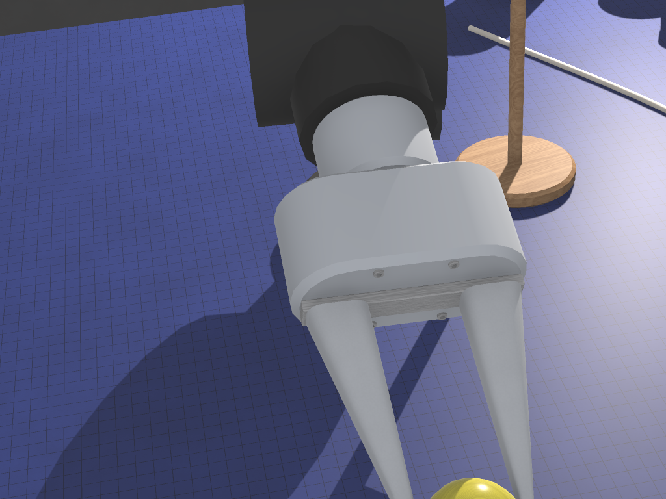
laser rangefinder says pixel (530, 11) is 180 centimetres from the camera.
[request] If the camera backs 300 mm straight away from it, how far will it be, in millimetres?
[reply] 2100
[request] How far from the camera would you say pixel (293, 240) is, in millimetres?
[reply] 750
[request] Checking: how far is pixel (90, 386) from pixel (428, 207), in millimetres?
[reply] 530
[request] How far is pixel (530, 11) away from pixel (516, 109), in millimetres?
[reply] 485
